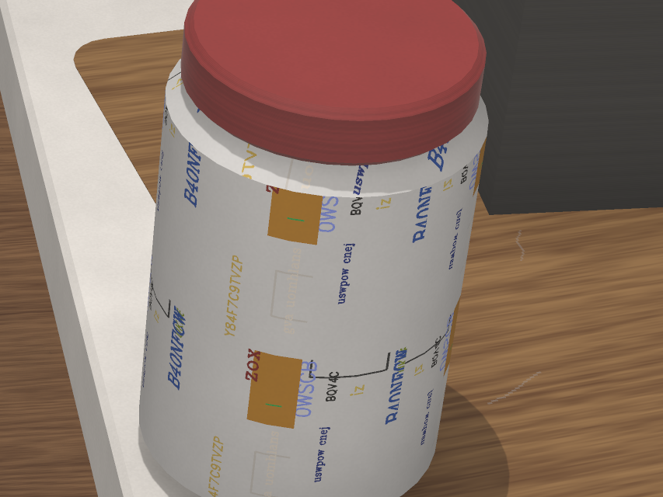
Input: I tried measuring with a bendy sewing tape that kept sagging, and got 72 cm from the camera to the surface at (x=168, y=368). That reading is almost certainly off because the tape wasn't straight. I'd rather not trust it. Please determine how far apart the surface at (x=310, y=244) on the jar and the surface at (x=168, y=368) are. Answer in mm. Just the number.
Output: 61
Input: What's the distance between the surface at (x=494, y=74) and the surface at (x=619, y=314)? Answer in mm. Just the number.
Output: 77
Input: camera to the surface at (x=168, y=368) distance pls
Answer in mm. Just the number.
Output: 652
